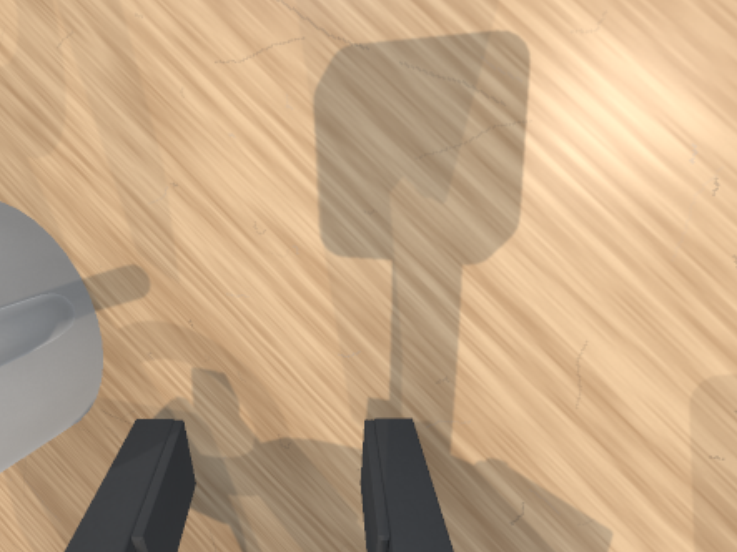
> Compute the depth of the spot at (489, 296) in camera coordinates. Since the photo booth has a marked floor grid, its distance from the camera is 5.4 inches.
It's 5.4 inches.
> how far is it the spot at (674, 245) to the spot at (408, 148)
Straight line: 2.8 inches.
